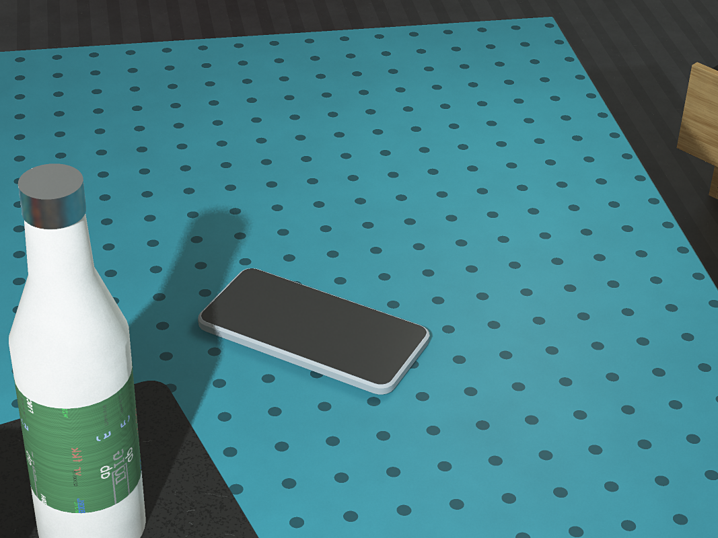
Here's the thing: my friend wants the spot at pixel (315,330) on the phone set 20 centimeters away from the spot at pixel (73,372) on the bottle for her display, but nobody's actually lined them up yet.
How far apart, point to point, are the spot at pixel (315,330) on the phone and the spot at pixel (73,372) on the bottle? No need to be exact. I'd say 26 centimeters.
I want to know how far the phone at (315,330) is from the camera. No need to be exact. I'd estimate 95 centimeters.
